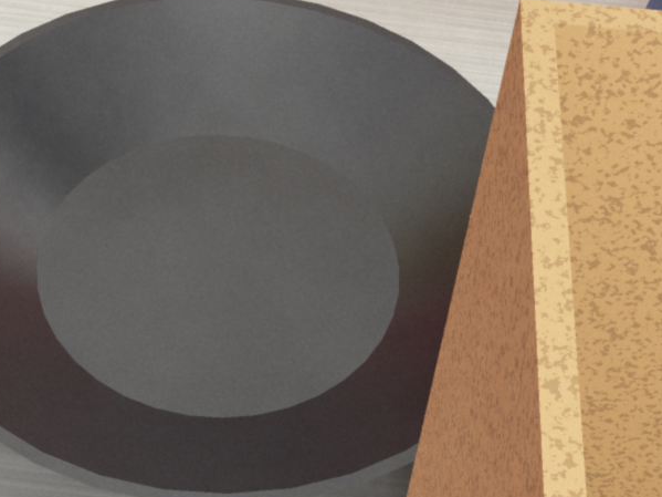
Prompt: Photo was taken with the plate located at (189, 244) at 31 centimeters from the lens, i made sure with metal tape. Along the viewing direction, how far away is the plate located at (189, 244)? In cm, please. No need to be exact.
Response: 31 centimeters

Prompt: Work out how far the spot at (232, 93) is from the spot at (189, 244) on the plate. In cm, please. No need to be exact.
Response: around 4 centimeters

